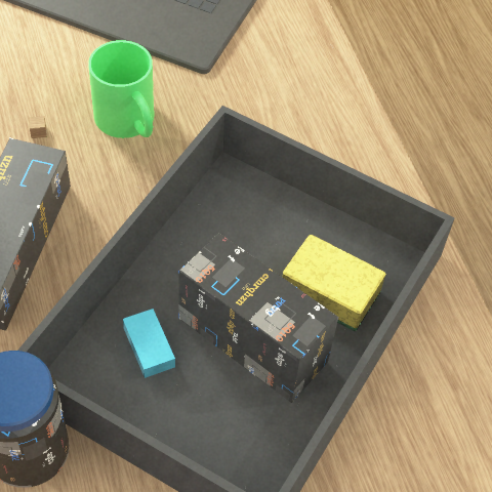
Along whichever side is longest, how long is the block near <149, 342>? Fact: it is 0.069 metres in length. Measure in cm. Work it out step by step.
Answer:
Physical size ≈ 6.9 cm (as stated)
Answer: 6.9 cm
